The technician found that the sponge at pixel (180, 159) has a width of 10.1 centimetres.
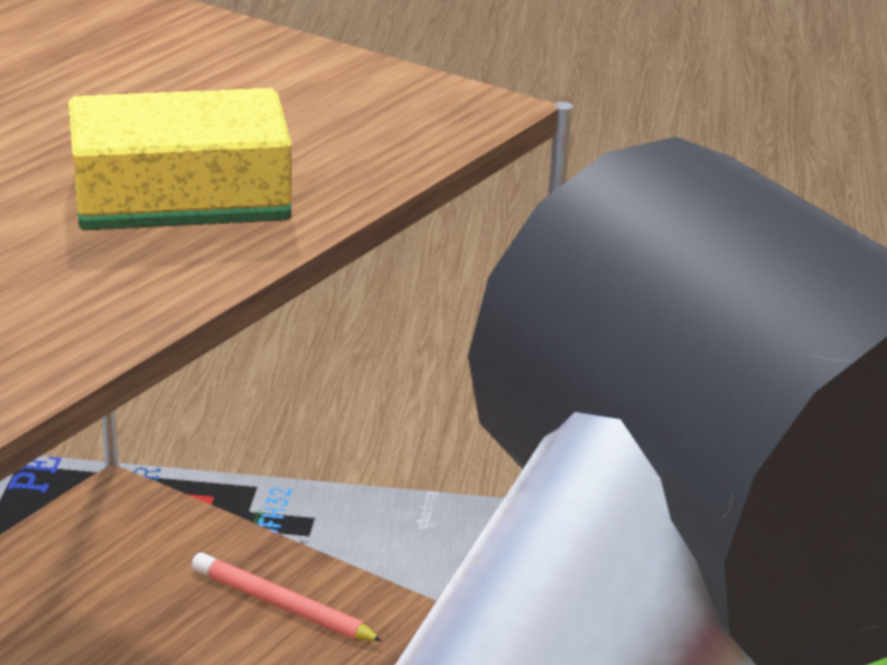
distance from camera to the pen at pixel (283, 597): 134.7 centimetres
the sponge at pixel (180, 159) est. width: 10.1 centimetres
